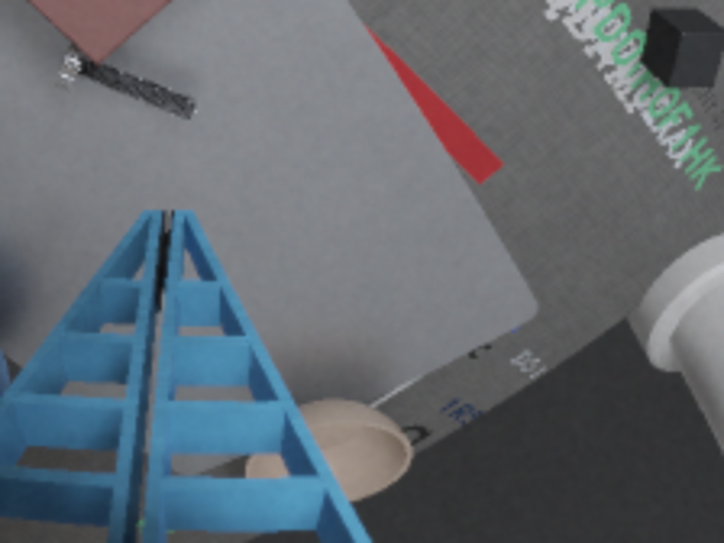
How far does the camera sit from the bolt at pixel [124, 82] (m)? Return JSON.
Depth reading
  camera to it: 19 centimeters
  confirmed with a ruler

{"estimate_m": 0.19}

